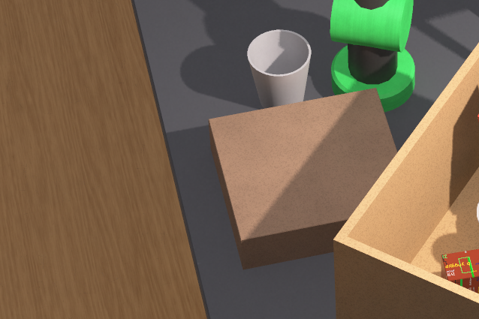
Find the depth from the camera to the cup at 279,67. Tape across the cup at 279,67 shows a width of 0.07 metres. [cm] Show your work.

Actual span = 7.0 cm (as stated)
Edges: (252, 72), (309, 61)
Apparent span = sqrt((309 - 252)^2 + (72 - 61)^2) = 58 px
Focal length: about 2680 px
Distance = focal length * actual span / apparent span = 2680 * 7.0 / 58 = 323.4 cm
